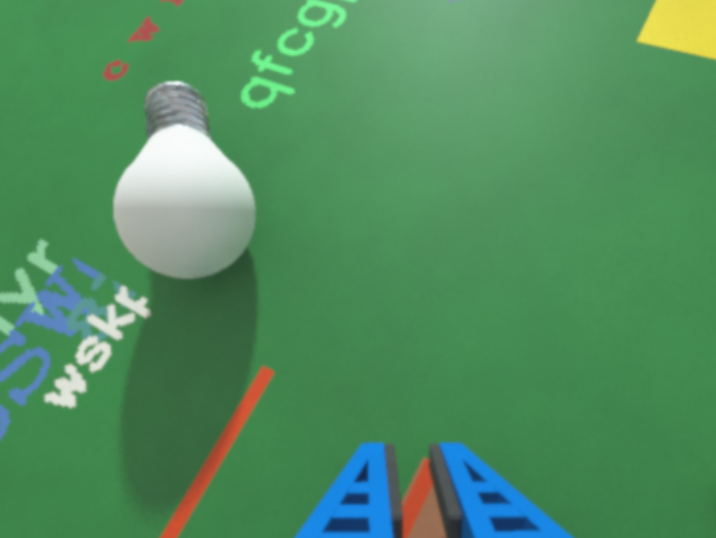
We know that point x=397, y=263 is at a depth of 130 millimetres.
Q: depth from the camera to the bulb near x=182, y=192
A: 114 millimetres from the camera.
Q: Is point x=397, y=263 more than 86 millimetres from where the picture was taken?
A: Yes
